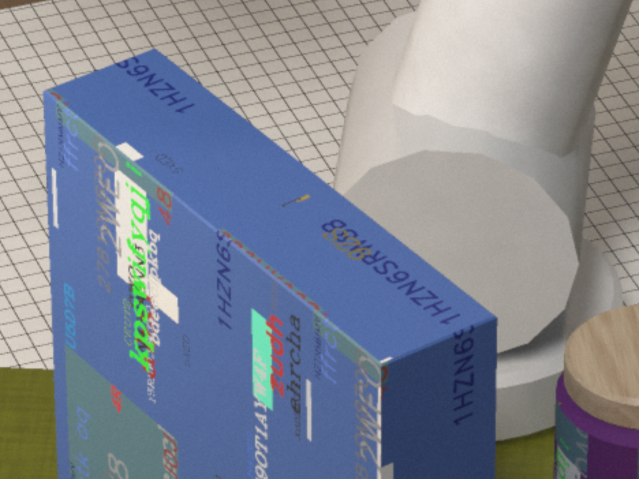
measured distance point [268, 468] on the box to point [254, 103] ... 0.55 m
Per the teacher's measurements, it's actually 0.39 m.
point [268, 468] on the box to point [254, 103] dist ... 0.39 m
